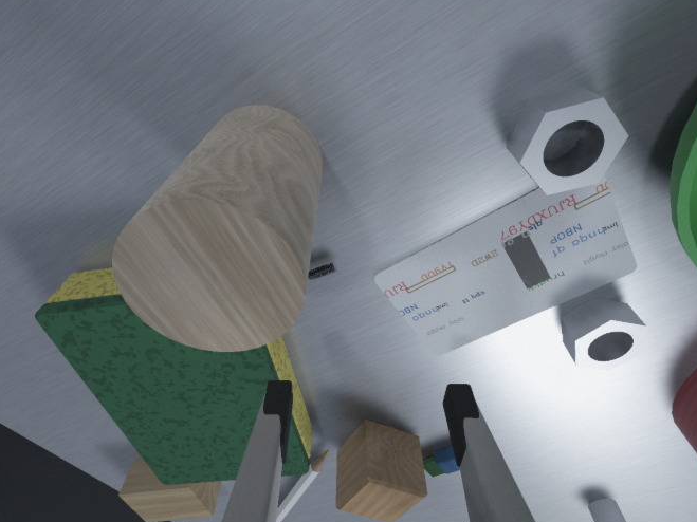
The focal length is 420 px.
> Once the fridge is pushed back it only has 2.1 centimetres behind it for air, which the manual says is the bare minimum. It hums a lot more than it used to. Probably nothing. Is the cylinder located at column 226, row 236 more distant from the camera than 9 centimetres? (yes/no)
no
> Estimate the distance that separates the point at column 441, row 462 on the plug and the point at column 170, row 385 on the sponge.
about 14.5 centimetres
